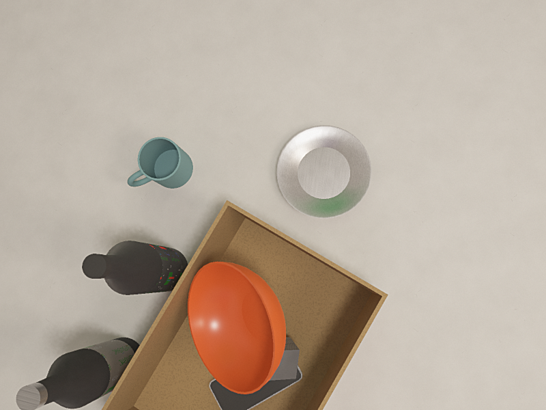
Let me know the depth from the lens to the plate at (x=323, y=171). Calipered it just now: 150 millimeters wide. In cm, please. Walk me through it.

Physical size ~ 15.0 cm, as given
Opposite edges: (276, 171), (370, 171)
Size in the image = 370 - 276 = 94 px
Focal length ~ 550 px
Depth = focal length * physical size / size in the image = 550 * 15.0 / 94 = 87.8 cm
